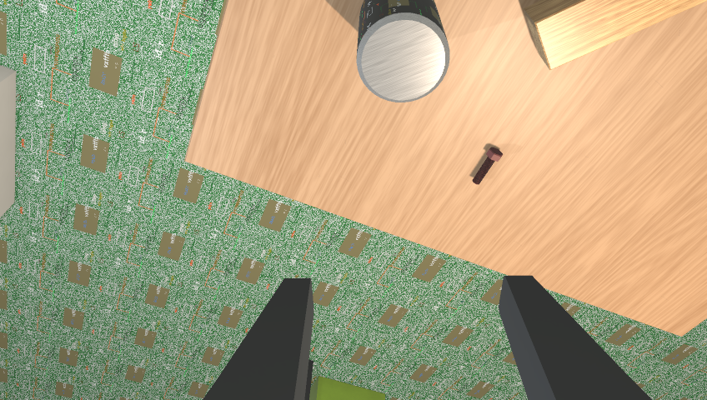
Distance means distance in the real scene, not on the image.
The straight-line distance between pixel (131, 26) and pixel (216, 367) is 147.3 centimeters.
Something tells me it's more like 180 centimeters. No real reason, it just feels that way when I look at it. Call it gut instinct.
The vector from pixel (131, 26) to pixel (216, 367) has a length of 147.3 centimeters.
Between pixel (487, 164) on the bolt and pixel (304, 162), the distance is 21 centimeters.
